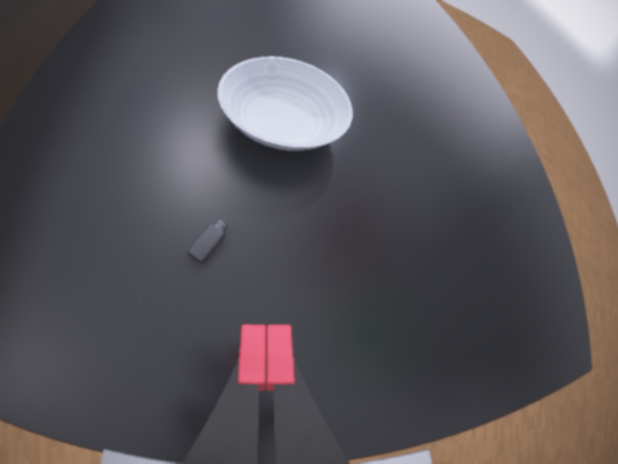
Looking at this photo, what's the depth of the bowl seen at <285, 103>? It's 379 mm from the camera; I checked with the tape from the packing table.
379 mm

